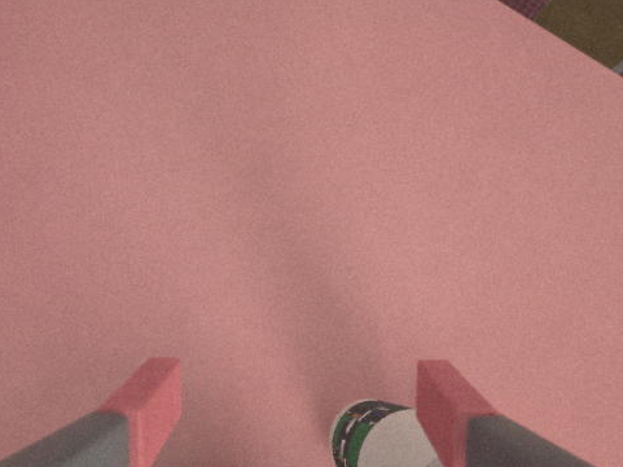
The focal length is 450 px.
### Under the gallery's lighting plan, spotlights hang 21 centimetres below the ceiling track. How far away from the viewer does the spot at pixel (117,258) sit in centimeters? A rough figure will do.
Approximately 30 centimetres.

